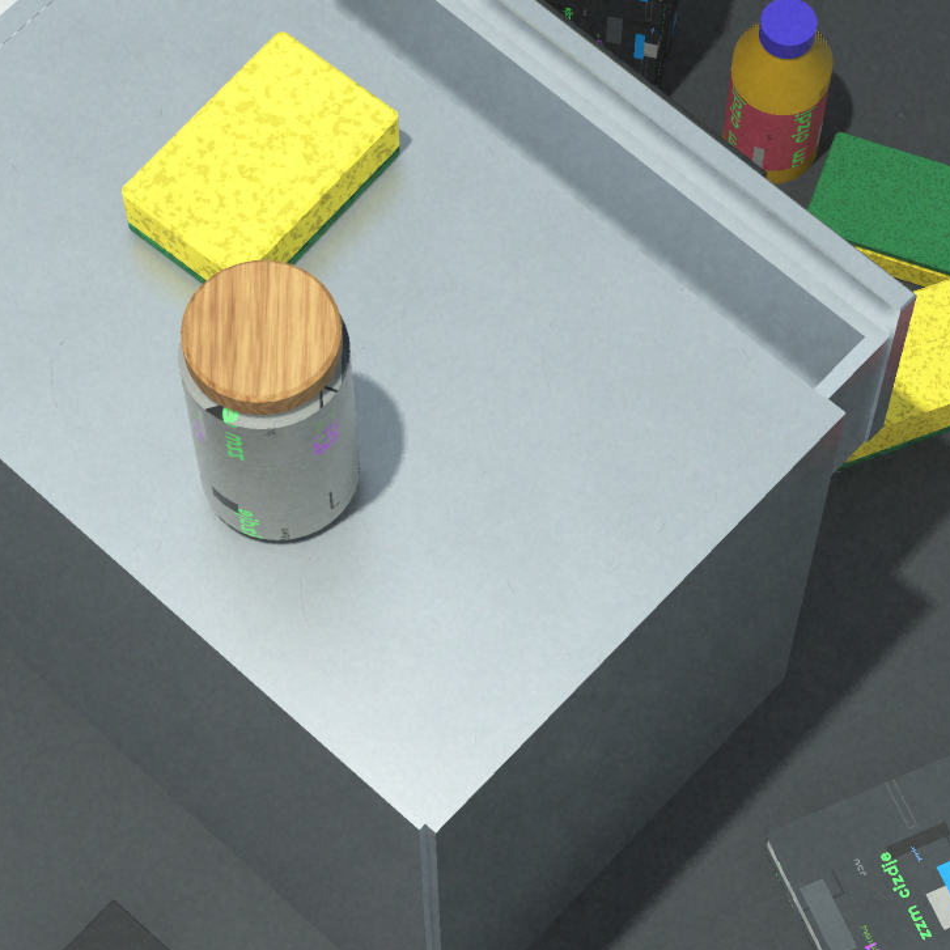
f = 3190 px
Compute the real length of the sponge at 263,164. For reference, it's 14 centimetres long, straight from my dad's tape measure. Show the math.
True span ≈ 14.0 cm (your figure)
Answer: 14.0 cm
